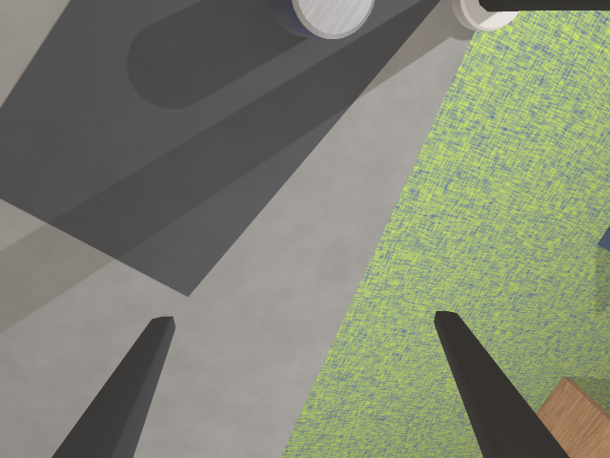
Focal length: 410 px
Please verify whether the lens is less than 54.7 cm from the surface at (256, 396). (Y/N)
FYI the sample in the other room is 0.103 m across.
N
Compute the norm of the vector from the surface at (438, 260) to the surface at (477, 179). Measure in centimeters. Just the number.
33.6
